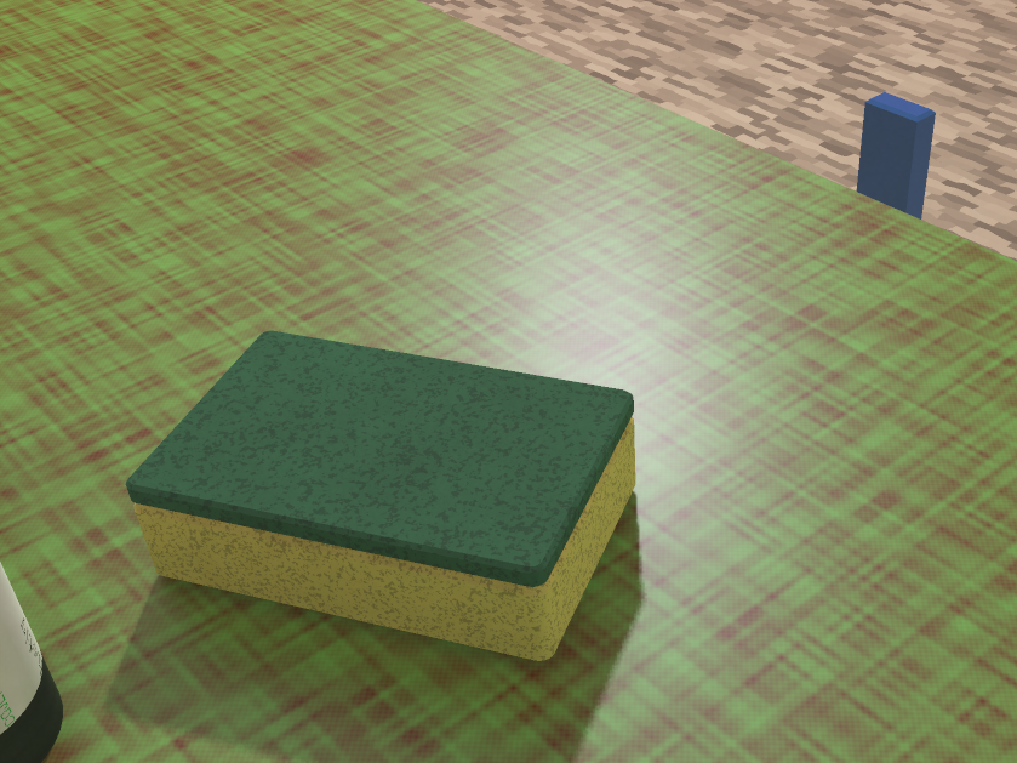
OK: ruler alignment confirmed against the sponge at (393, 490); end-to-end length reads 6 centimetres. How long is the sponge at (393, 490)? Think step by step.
True size = 6.0 cm (given)
No estimate is needed, so the answer is 6.0 cm.
